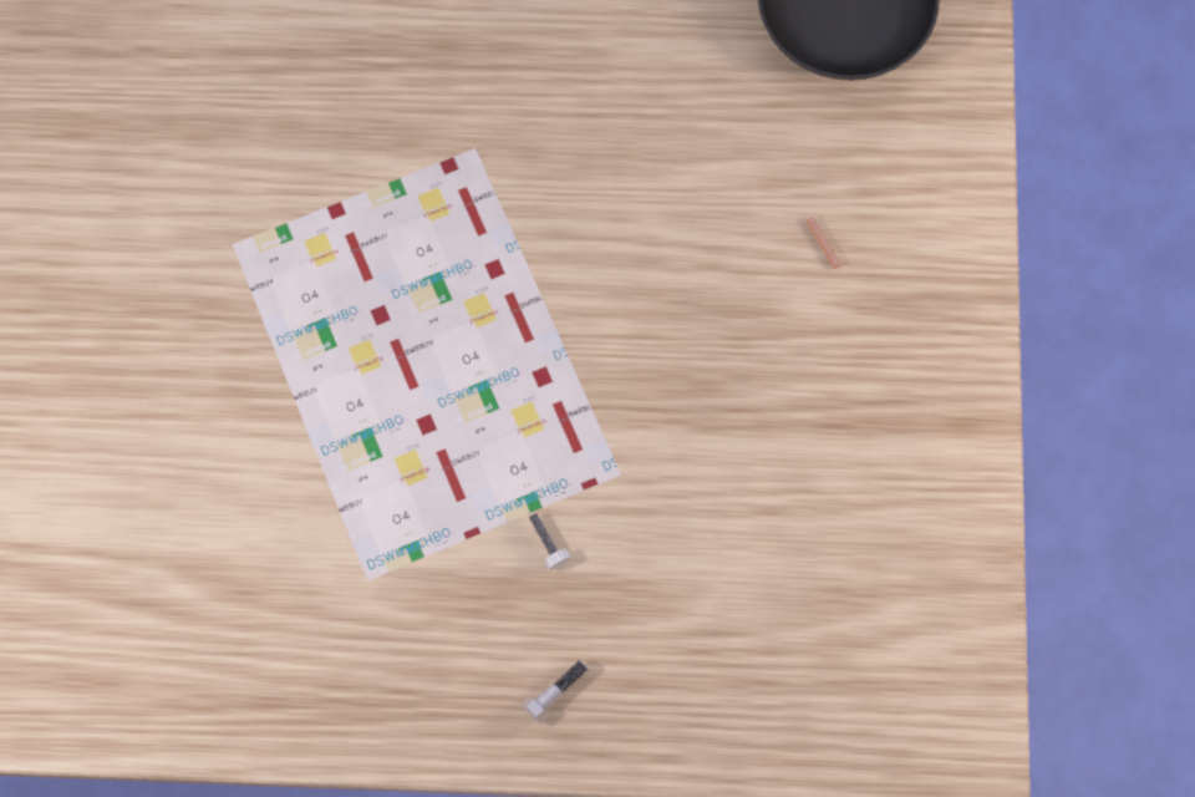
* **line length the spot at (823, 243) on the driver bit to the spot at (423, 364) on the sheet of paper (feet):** 1.1
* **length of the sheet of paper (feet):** 1
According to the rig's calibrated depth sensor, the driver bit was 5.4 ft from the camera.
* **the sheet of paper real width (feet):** 0.7
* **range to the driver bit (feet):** 5.4
